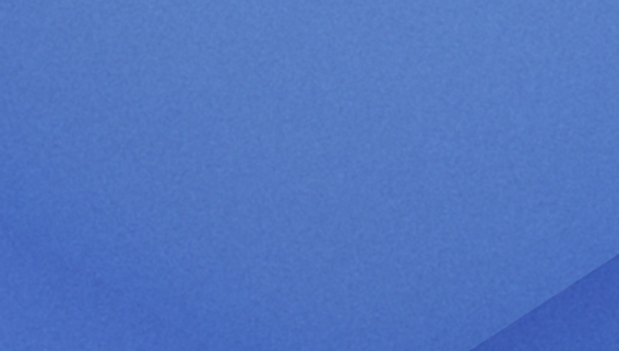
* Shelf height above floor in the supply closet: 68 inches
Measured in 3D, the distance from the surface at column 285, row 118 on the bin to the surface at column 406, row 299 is 3.2 inches.
